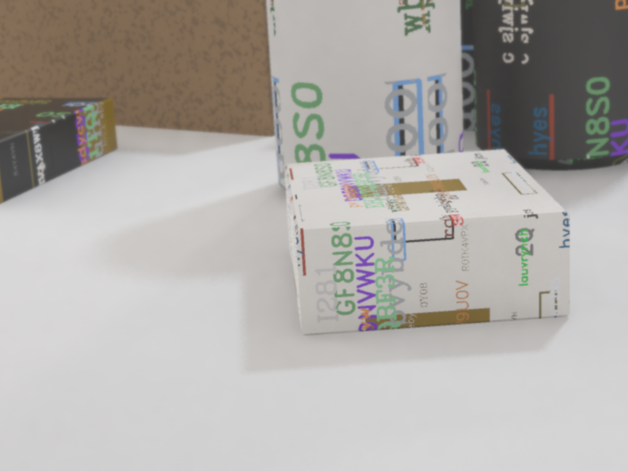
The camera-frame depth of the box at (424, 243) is 33.8 centimetres.
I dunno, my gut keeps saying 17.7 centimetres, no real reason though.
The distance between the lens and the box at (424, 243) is 33.8 centimetres.
